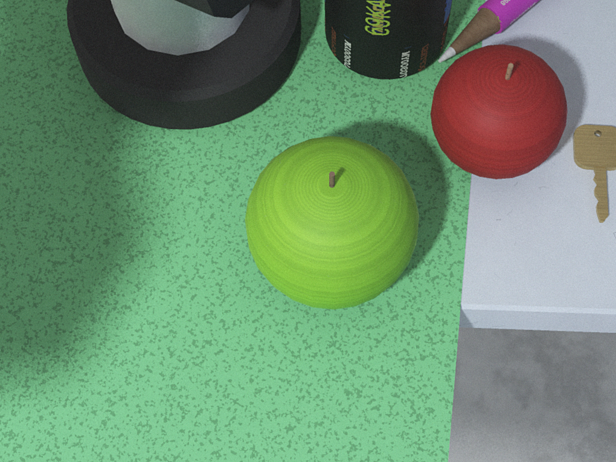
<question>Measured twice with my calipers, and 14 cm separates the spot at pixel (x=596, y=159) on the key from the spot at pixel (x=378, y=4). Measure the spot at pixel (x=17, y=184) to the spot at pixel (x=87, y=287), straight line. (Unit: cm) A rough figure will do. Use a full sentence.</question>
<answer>A straight line from the spot at pixel (x=17, y=184) to the spot at pixel (x=87, y=287) would be 7 cm long.</answer>
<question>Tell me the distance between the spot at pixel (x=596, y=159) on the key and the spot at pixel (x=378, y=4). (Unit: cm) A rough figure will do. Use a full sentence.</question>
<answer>The 3D distance between the spot at pixel (x=596, y=159) on the key and the spot at pixel (x=378, y=4) comes to 14 cm.</answer>
